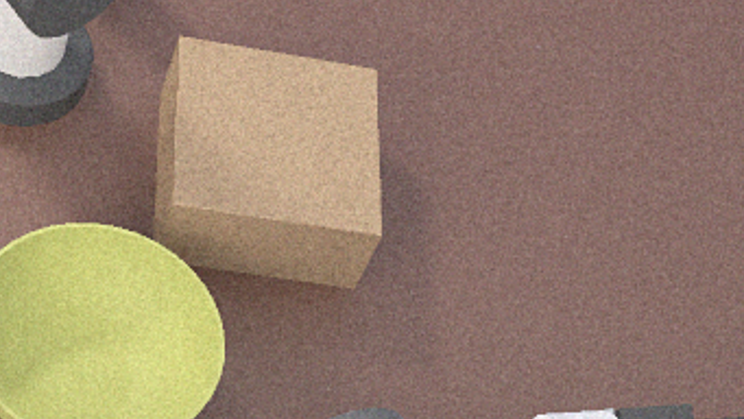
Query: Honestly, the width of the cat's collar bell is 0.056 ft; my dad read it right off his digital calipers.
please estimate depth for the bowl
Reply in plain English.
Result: The depth is 4.9 ft.
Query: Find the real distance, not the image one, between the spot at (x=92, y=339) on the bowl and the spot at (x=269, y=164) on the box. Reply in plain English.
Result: About 0.6 ft, straight-line.
